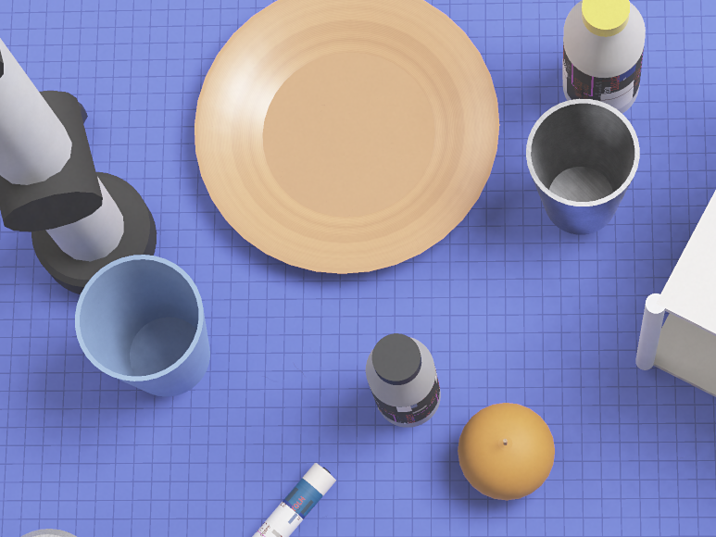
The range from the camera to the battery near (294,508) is 5 feet.
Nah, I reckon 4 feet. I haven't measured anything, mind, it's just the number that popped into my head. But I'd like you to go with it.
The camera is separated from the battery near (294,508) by 5 feet.
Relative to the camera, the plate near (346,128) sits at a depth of 5 feet.
